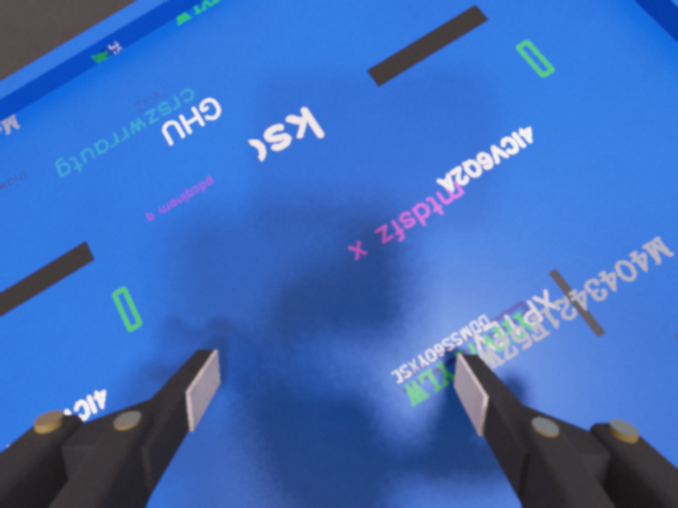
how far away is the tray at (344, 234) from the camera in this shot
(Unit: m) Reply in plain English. Roughly 0.12 m.
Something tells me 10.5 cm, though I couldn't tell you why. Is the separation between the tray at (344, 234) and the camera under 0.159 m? yes
